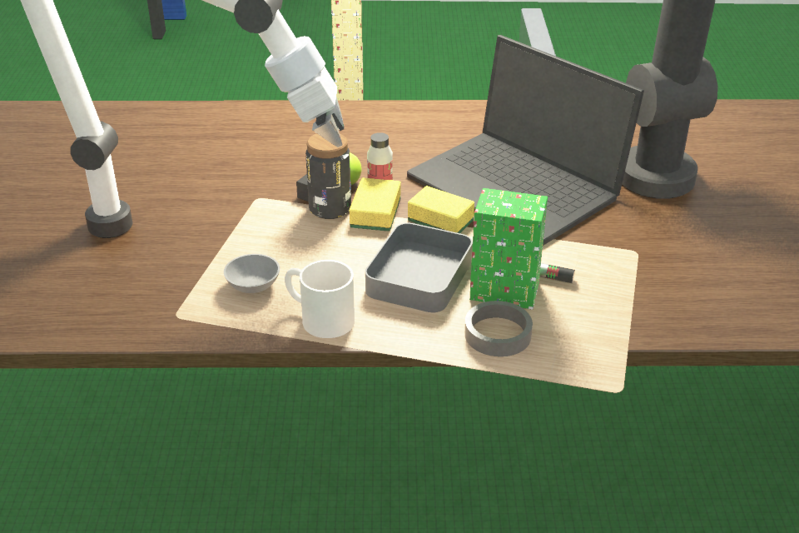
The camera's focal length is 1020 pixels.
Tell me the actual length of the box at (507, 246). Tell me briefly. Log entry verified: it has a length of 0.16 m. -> The longest visible dimension of the box at (507, 246) is 0.16 m.
